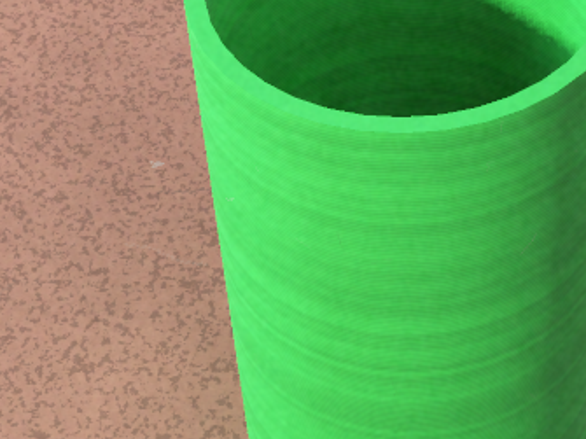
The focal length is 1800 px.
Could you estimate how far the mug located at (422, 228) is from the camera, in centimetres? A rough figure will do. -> Approximately 26 centimeters.
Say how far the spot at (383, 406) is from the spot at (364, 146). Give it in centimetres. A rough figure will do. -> Around 6 centimeters.
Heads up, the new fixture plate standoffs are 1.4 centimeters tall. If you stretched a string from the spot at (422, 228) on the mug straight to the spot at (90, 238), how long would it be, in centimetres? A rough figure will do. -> Around 14 centimeters.
